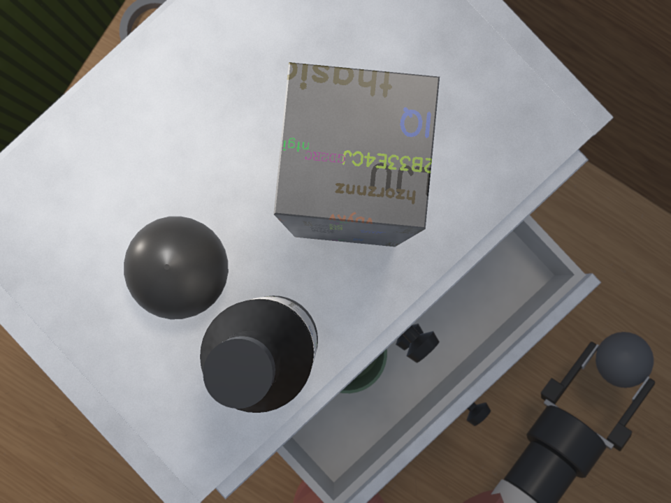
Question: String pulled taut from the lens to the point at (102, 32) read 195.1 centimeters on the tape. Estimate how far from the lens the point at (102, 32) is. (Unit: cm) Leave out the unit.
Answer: 195.1

